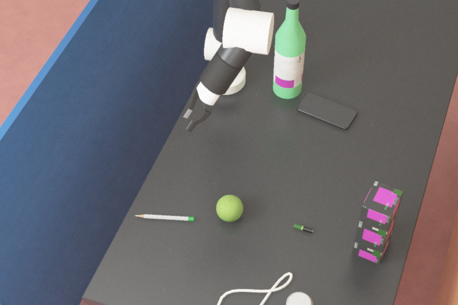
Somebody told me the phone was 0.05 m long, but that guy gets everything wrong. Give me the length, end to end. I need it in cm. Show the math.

Depth ≈ 211.2 cm
Edge pixels: (301, 100), (353, 121)
Size in the image = √((353 − 301)² + (121 − 100)²) = 56 px
Focal length ≈ 810 px
Real size = depth × size in the image / focal length = 211.2 × 56 / 810 = 14.6 cm
